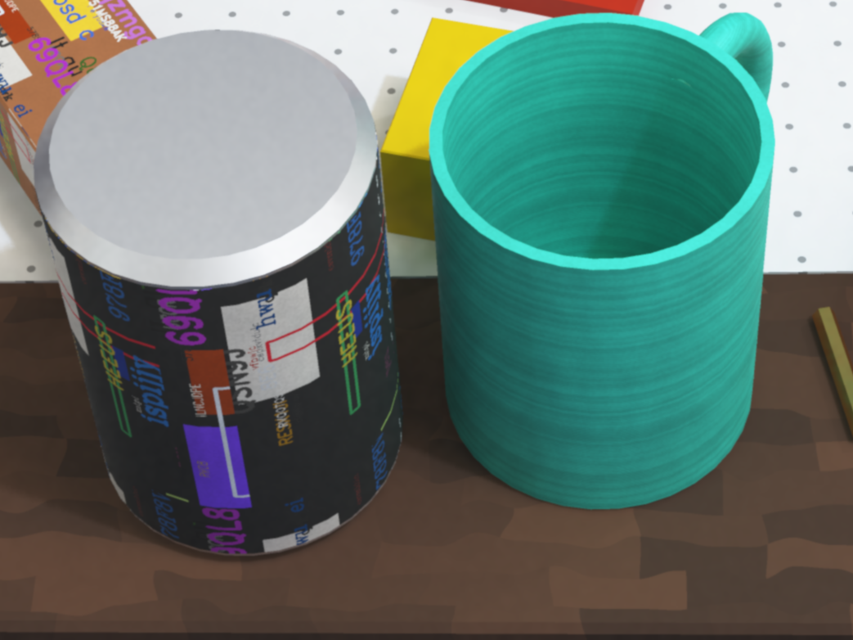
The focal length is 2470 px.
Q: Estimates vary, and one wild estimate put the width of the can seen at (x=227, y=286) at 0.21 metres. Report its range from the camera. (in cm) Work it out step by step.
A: True size ~ 7.2 cm
Opposite edges: (71, 333), (387, 251)
Size in the image = sqrt((387 - 71)**2 + (333 - 251)**2) = 326 px
Depth = focal length * true size / size in the image = 2470 * 7.2 / 326 = 54.6 cm
